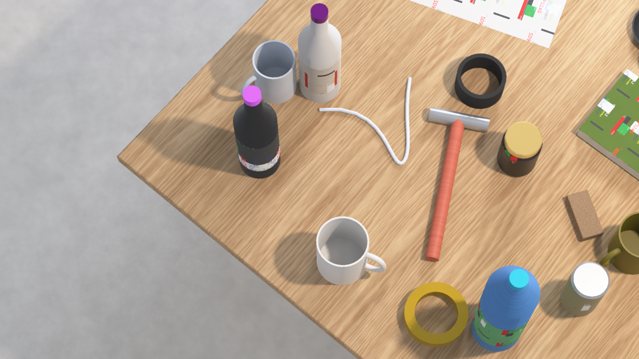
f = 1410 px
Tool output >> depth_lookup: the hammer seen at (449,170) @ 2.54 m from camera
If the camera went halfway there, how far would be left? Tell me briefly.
That comes to 1.27 m.
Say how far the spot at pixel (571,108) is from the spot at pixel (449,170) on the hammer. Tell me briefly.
0.27 m
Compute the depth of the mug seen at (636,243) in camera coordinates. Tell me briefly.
2.51 m from the camera.
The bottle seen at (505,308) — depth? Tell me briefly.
The depth is 2.22 m.
